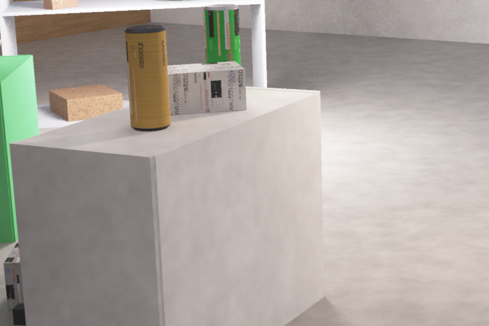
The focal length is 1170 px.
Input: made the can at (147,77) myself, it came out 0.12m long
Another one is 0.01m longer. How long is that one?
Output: 0.13m
